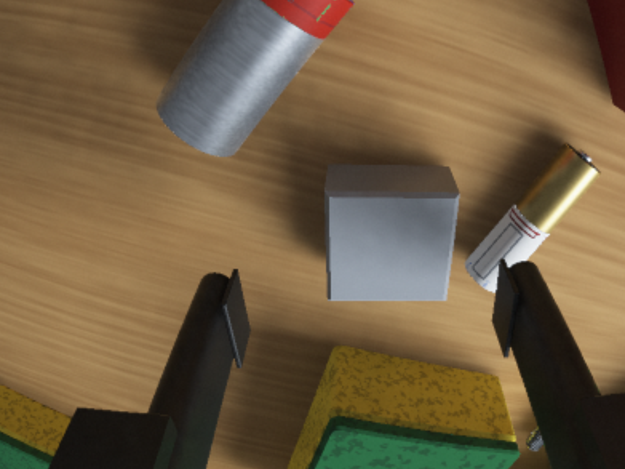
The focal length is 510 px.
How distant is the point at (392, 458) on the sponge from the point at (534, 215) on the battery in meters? It comes to 0.091 m.
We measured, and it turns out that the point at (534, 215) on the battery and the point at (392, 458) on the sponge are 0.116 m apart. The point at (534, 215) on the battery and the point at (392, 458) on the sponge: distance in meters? That's given as 0.116 m.
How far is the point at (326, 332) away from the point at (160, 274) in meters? 0.08 m
